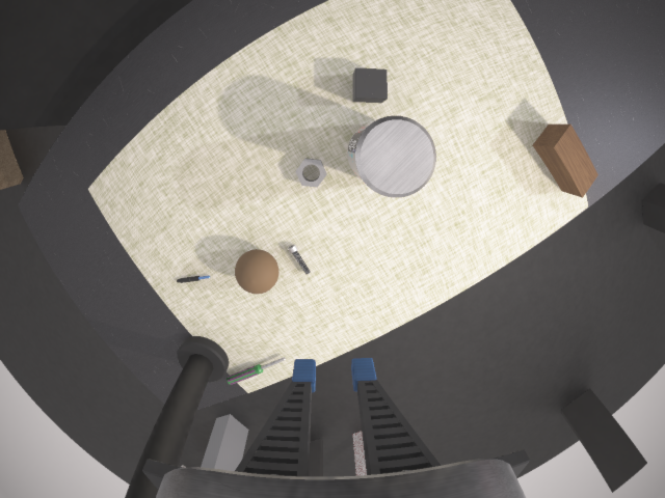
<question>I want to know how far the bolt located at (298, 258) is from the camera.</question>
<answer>The bolt located at (298, 258) has a depth from the camera of 15.1 inches.</answer>
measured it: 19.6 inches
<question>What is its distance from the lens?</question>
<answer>The depth at the bolt located at (298, 258) is 19.6 inches.</answer>
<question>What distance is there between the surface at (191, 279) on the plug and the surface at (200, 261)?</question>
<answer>The distance from the surface at (191, 279) on the plug to the surface at (200, 261) is 1.5 inches.</answer>
